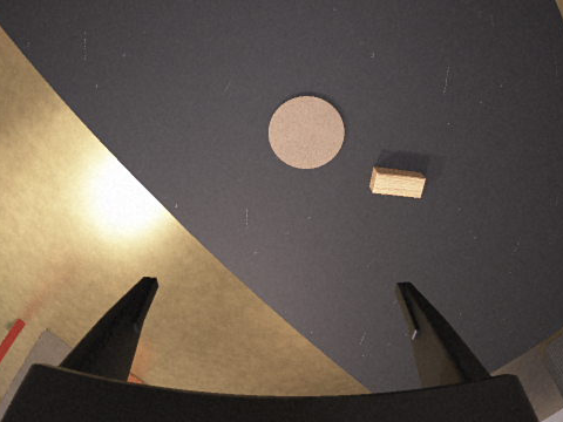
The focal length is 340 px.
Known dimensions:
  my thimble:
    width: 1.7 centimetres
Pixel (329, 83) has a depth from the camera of 37.1 centimetres.
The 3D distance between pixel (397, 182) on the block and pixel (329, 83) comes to 14.6 centimetres.
